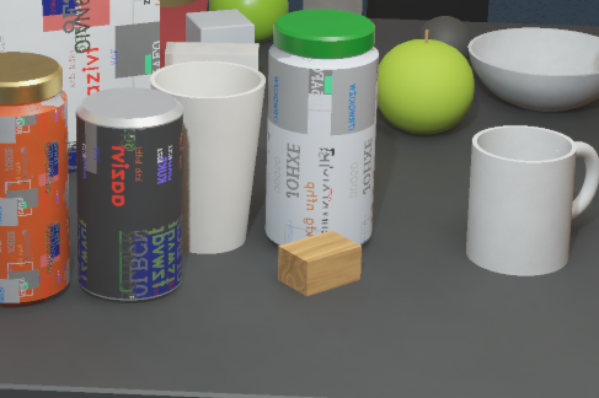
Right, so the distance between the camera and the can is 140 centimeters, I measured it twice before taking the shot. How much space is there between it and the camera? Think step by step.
Distance ≈ 140.0 cm (given)
Answer: 140.0 cm
